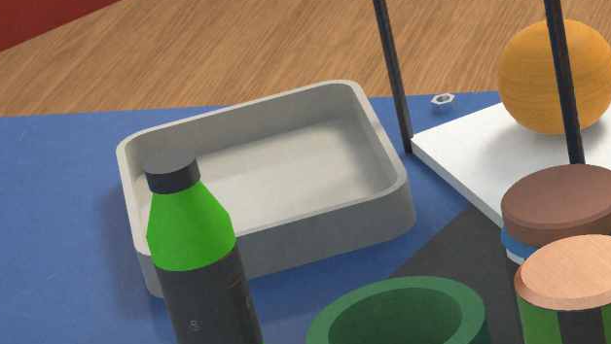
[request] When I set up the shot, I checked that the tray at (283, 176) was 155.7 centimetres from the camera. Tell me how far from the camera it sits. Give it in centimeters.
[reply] It's 155.7 centimetres away.
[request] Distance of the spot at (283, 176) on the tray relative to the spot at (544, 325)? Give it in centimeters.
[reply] 56.6 centimetres
